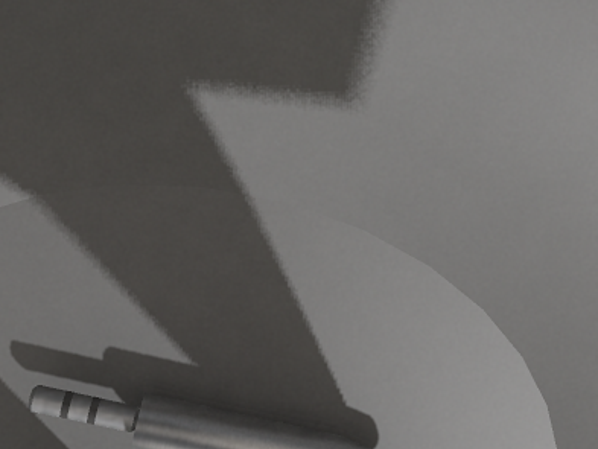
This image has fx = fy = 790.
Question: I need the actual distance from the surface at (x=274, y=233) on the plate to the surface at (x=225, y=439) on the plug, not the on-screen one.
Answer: 29 millimeters.

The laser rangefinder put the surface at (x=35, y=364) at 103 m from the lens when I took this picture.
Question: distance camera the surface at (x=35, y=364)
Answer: I think there's been a mix-up: it looks like 103 millimeters, not 103 m.

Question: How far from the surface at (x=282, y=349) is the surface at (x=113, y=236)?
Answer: 26 millimeters.

